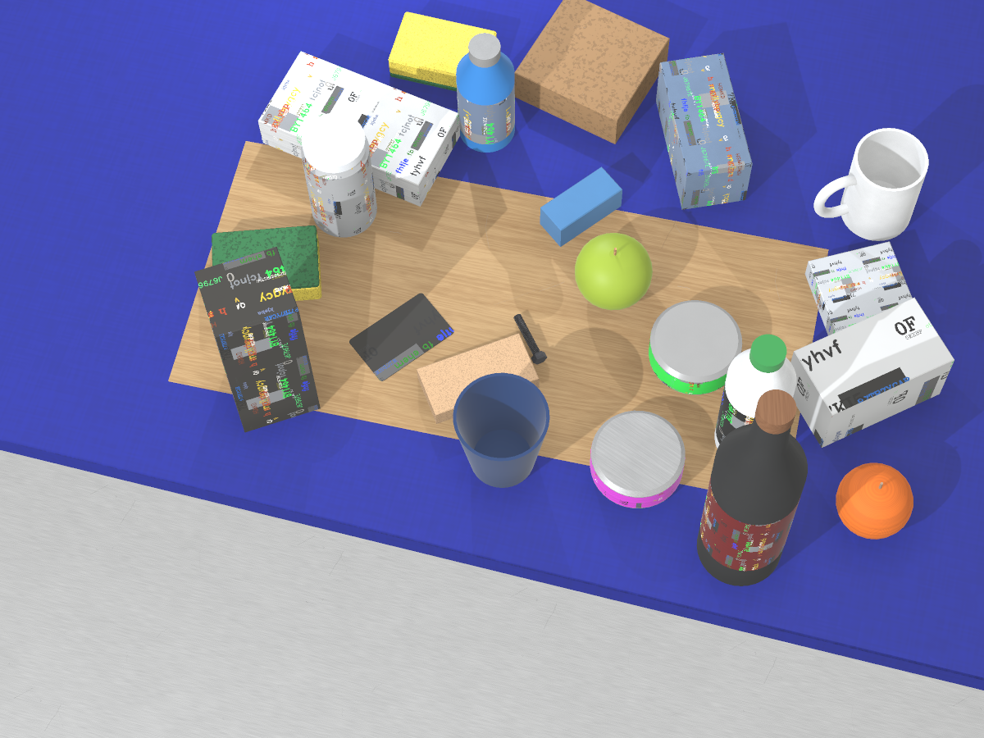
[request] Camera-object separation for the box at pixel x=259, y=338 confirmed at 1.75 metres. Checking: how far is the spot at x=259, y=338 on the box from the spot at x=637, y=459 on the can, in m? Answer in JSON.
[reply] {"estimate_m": 0.37}
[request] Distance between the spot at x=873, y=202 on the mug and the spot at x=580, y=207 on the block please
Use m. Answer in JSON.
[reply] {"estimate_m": 0.28}
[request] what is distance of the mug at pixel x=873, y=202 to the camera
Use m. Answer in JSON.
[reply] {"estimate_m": 1.92}
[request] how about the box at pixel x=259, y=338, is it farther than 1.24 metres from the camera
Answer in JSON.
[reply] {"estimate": true}
